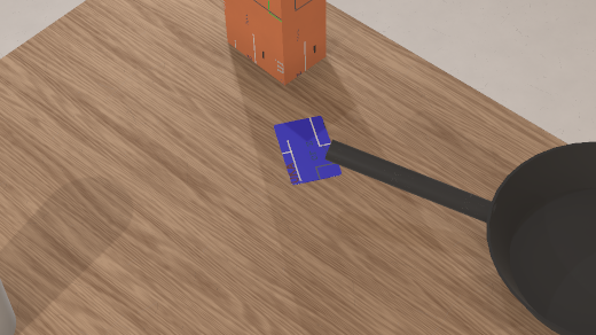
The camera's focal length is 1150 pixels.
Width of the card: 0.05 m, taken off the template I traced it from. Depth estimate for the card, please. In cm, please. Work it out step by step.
Physical size ≈ 5.0 cm (given)
Endpoints: (283, 157), (330, 142)
Size in pixels = √((330 − 283)² + (157 − 142)²) = 49 px
Depth = focal length × physical size / size in pixels = 1150 × 5.0 / 49 = 117.3 cm
